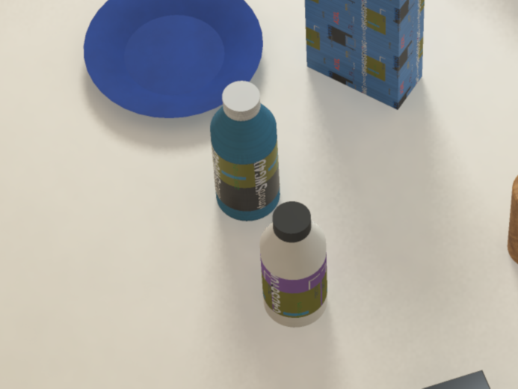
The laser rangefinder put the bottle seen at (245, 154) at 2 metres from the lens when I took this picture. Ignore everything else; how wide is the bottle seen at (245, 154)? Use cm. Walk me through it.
Distance from the camera ≈ 200.0 cm (from the question)
Edges: (212, 153), (277, 148)
Span in pixels = √((277 − 212)² + (153 − 148)²) = 65 px
Focal length ≈ 2420 px
True span = distance from the camera × span in pixels / focal length = 200.0 × 65 / 2420 = 5.4 cm
